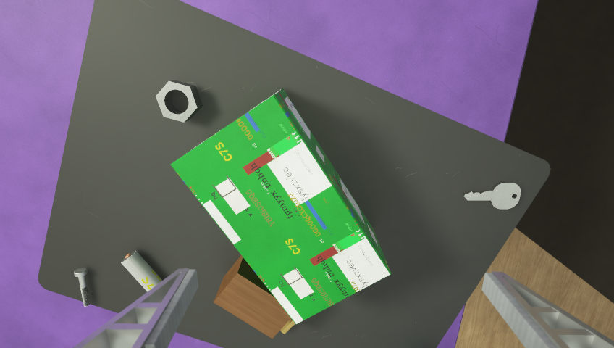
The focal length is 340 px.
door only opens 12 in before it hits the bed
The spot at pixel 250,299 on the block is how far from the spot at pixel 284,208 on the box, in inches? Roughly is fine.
Roughly 4 in.

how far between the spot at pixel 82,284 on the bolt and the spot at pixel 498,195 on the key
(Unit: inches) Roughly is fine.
Roughly 14 in.

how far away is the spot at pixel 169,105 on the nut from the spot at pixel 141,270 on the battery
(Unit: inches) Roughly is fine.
Roughly 5 in.

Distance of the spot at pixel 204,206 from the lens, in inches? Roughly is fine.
Roughly 8 in.

